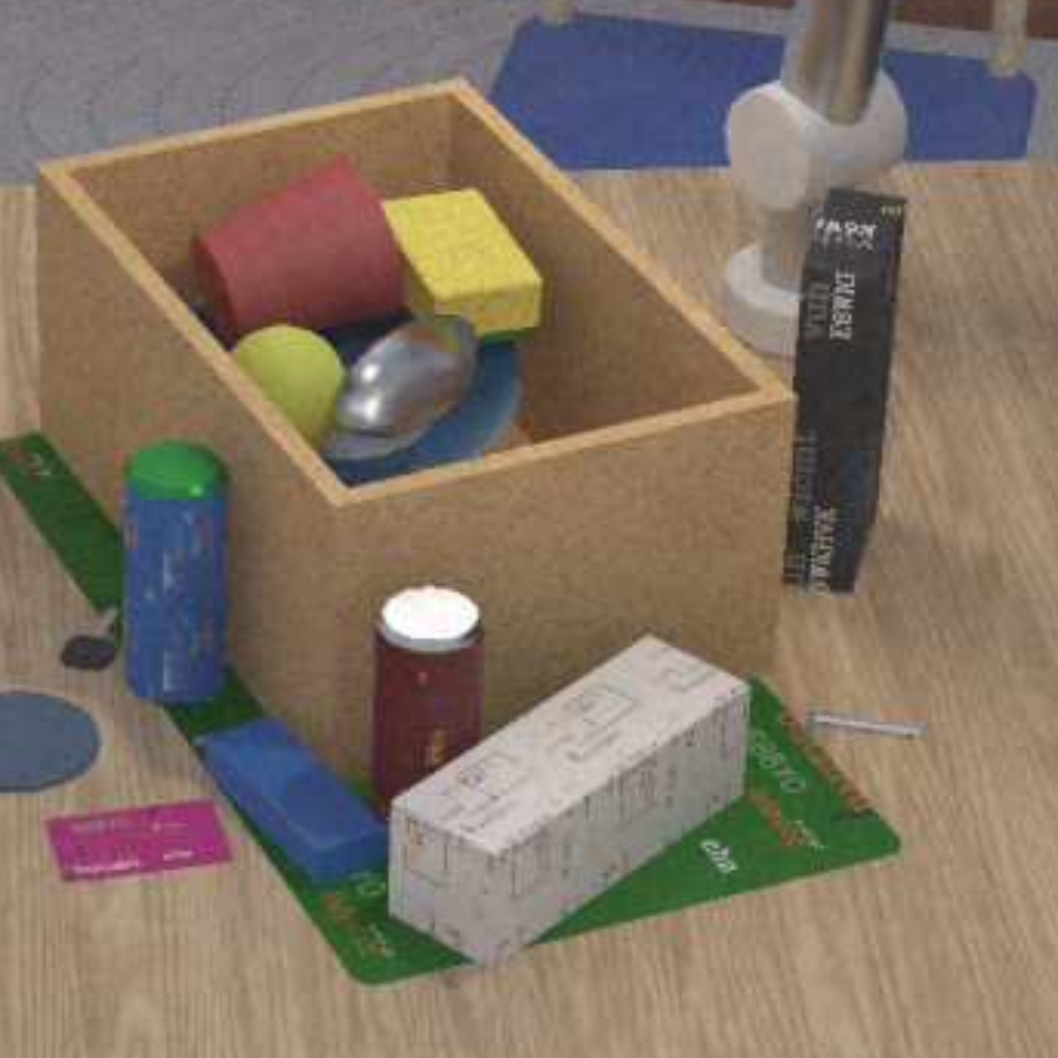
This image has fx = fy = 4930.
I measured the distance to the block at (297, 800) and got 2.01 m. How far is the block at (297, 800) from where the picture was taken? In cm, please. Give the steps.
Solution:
Distance from the camera ≈ 201.0 cm (your figure)
There's nothing to calculate: the depth is 201.0 cm.
